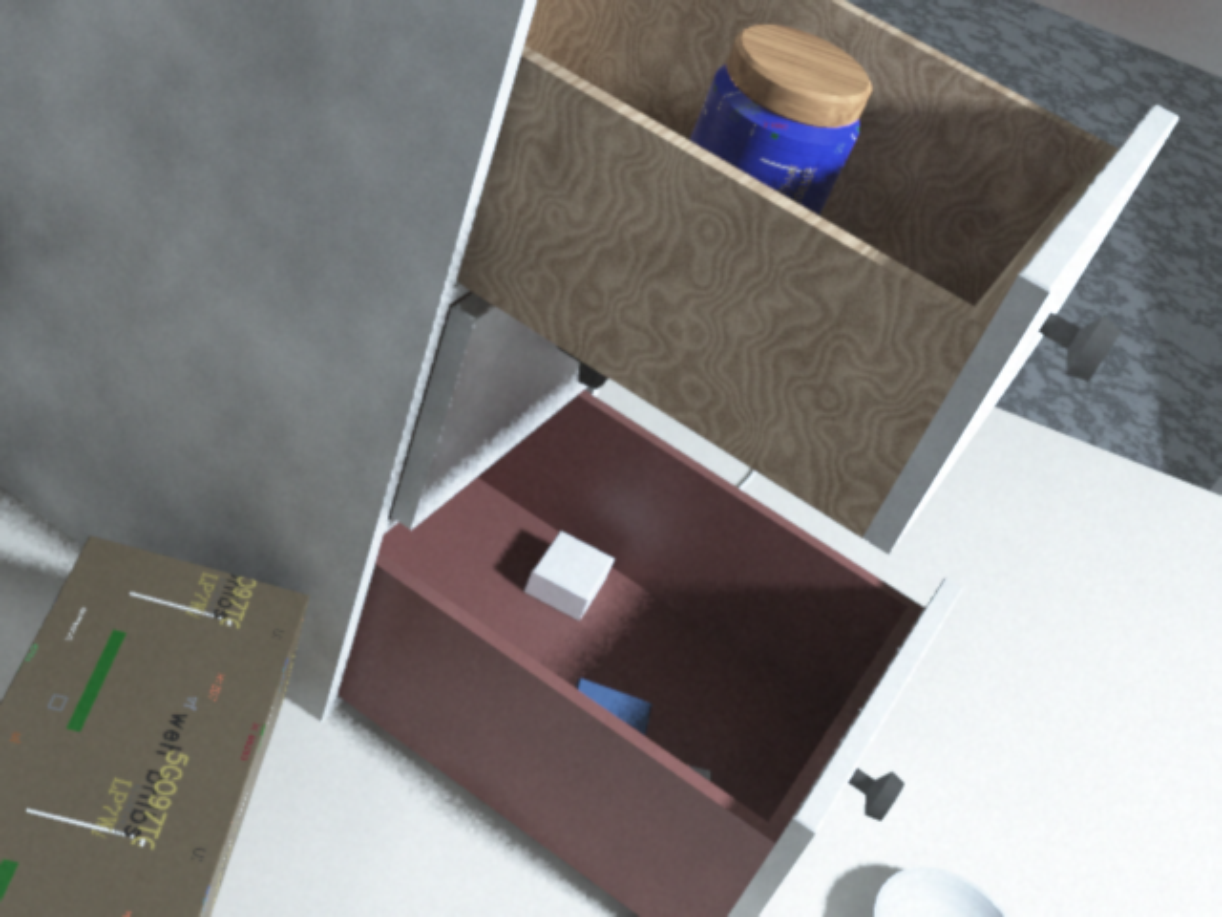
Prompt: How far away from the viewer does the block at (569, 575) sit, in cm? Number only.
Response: 87

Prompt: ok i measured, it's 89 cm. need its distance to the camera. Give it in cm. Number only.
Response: 89

